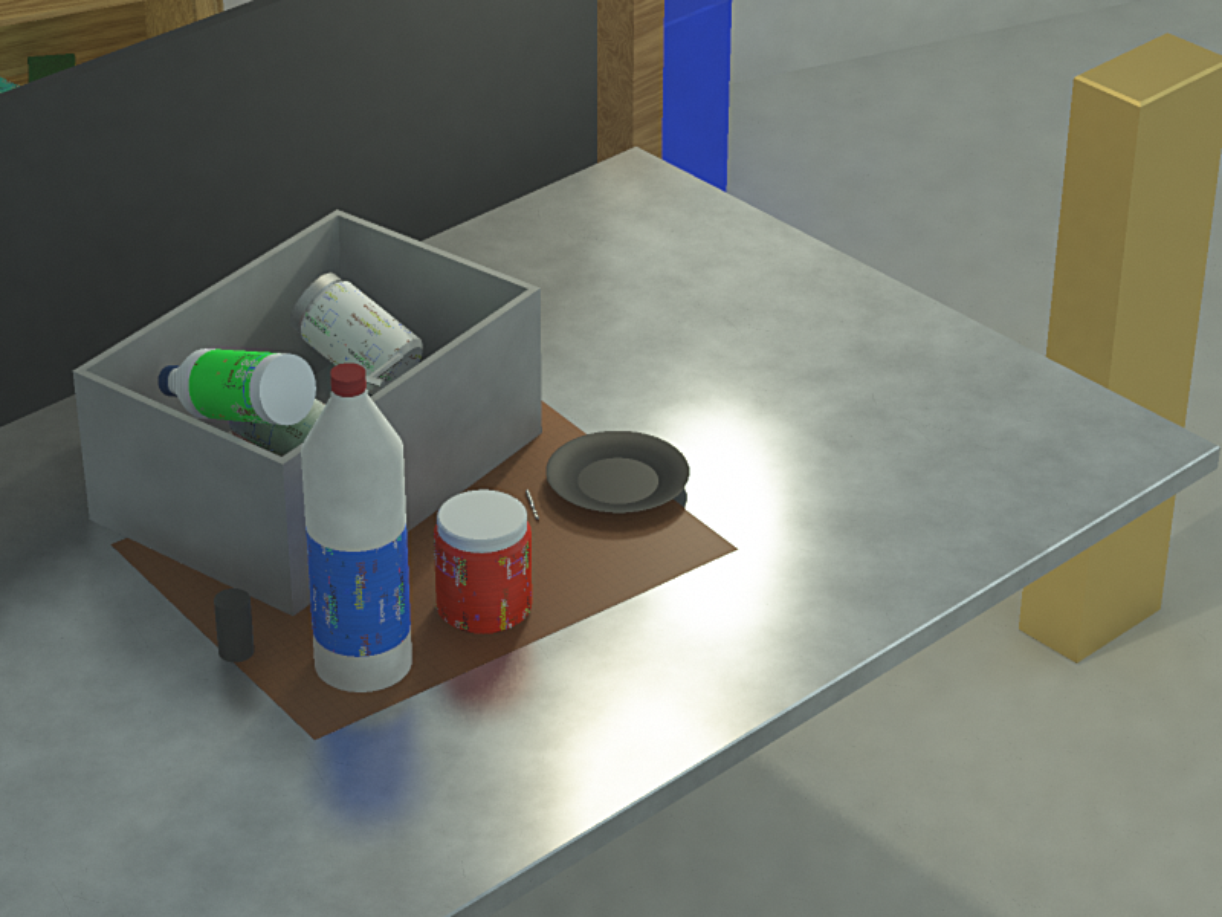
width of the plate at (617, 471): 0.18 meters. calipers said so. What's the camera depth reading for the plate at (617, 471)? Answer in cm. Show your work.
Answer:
True size ≈ 18.0 cm (from the question)
Endpoints: (546, 471), (689, 471)
Size in pixels = 689 − 546 = 143 px
Focal length ≈ 3040 px
Depth = focal length × true size ÷ size in pixels = 3040 × 18.0 ÷ 143 = 382.7 cm
